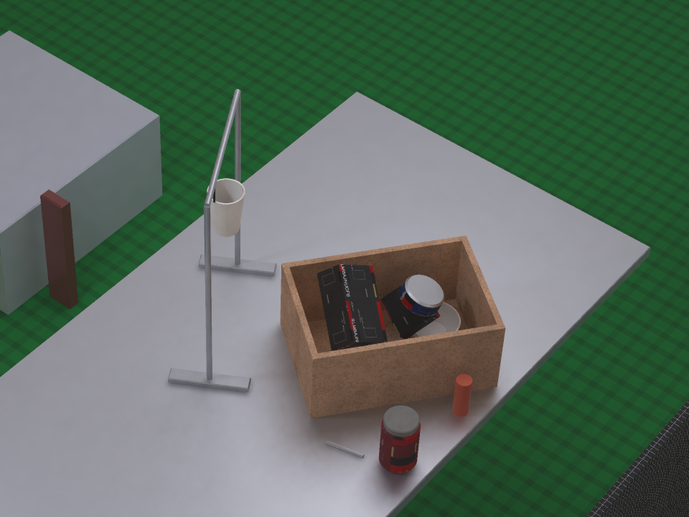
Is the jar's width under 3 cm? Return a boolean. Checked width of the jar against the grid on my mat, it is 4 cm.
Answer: False
